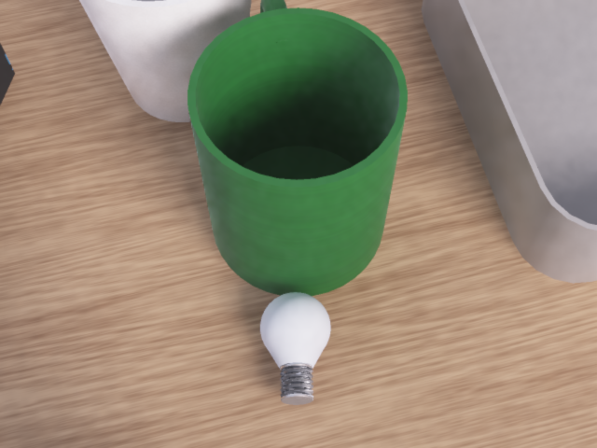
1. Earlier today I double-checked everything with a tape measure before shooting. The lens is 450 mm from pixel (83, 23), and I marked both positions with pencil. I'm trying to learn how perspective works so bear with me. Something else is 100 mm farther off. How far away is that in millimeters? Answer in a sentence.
That would be 550 mm.
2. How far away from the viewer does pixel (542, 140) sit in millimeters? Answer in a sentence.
The camera is separated from pixel (542, 140) by 411 mm.
